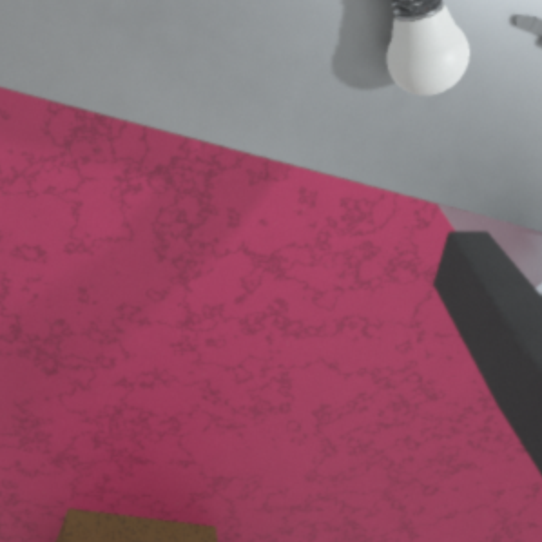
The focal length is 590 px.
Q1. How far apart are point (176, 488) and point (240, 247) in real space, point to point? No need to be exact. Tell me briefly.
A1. The Euclidean distance from point (176, 488) to point (240, 247) measures 35 inches.

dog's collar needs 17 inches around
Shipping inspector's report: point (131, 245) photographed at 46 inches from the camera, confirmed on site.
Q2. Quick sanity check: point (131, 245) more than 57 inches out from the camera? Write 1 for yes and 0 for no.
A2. 0

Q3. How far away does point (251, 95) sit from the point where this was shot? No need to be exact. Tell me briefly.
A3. The distance from the camera to point (251, 95) is 14 inches.

